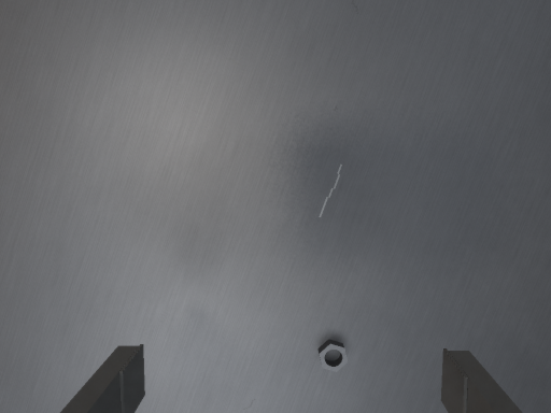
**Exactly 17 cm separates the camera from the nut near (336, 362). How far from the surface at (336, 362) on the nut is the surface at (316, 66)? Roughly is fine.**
It comes to 10 cm.

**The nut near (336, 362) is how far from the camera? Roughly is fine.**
Depth: 17 cm.

